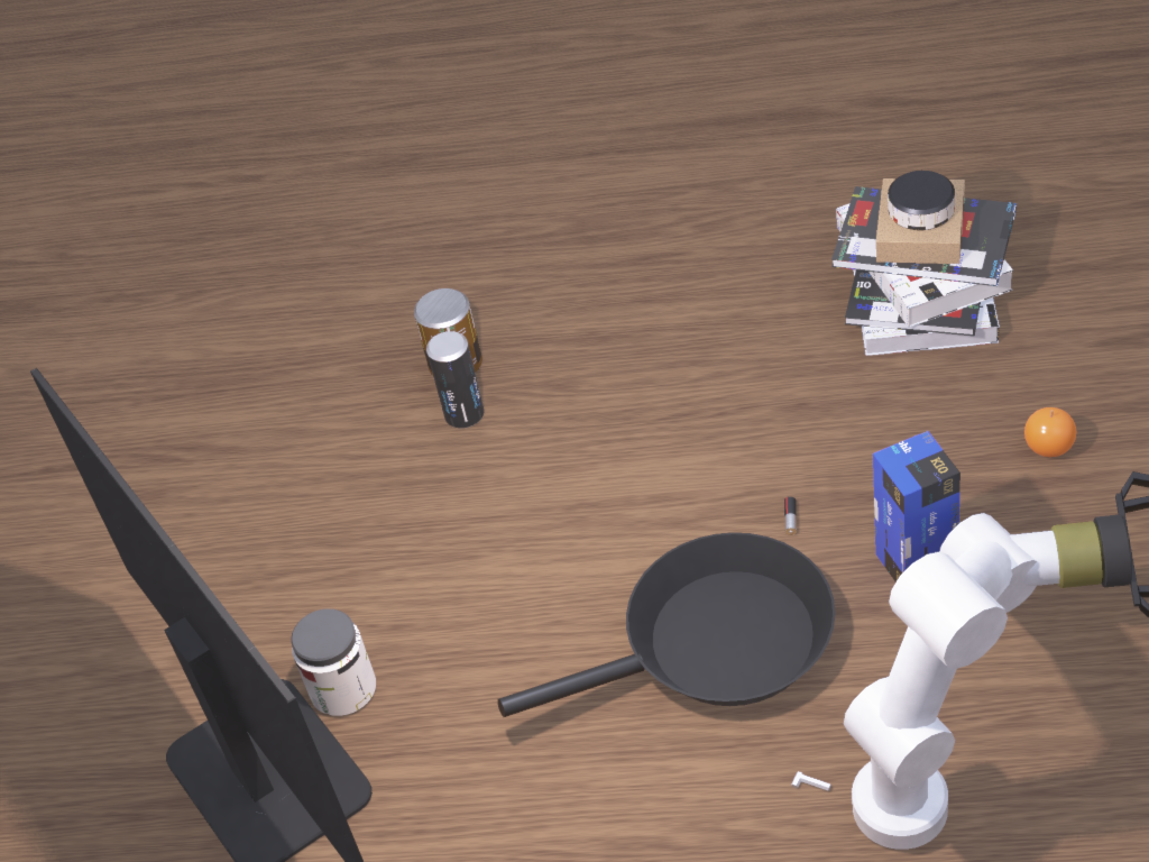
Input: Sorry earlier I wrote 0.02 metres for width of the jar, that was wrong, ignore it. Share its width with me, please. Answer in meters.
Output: 0.08
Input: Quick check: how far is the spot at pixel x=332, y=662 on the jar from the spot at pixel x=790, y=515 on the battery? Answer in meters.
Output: 0.58
